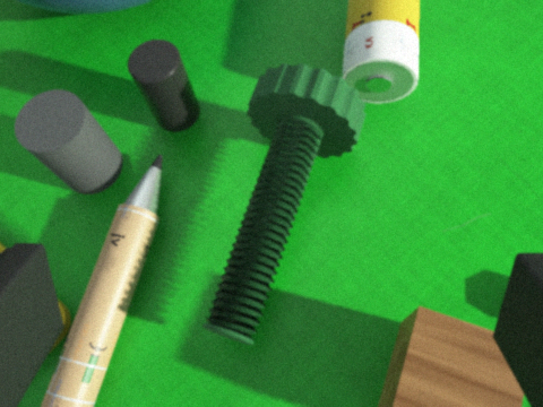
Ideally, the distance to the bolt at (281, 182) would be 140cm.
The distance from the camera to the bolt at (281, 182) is 18.4cm.
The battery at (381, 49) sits 20.3cm from the camera.
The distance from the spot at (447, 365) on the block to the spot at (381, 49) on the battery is 12.6cm.
